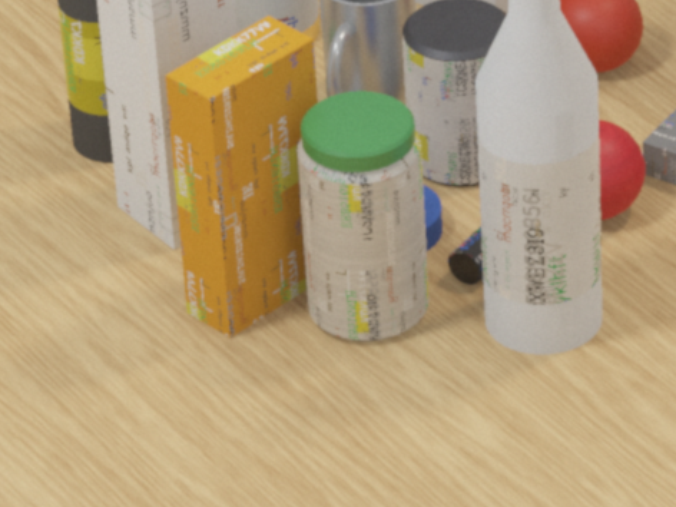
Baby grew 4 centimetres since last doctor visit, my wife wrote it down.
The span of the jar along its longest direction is 16 centimetres.
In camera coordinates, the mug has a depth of 286 centimetres.
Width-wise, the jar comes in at 8 centimetres.
